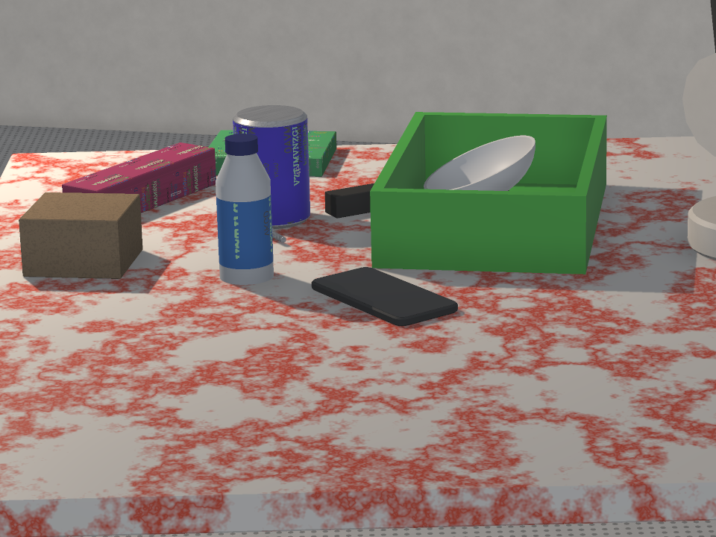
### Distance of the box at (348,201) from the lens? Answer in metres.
About 2.32 metres

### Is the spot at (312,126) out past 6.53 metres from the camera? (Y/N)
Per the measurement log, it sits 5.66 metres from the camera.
N

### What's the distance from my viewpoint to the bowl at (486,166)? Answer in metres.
About 2.36 metres

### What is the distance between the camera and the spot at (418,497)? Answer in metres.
About 1.67 metres

